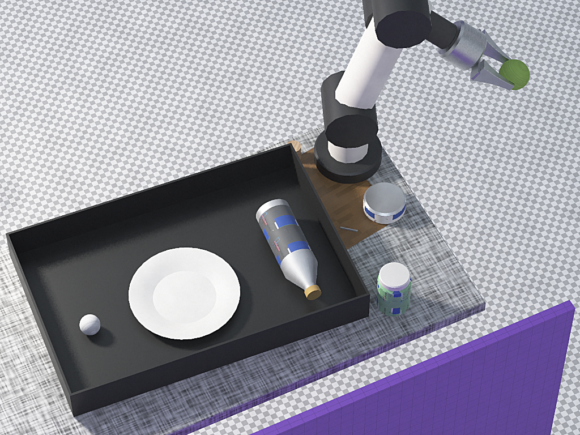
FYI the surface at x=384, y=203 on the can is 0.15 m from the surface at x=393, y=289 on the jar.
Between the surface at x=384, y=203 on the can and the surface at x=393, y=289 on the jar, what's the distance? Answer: 0.15 m
